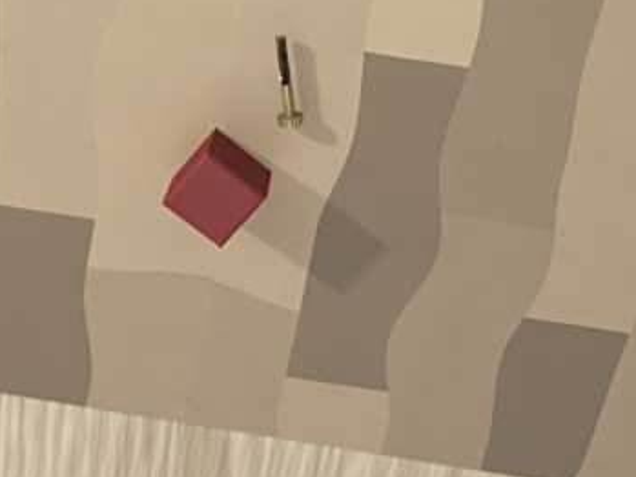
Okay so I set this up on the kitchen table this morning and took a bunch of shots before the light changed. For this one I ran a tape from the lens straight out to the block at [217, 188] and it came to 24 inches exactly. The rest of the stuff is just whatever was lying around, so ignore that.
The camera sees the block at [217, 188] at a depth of 24 inches.
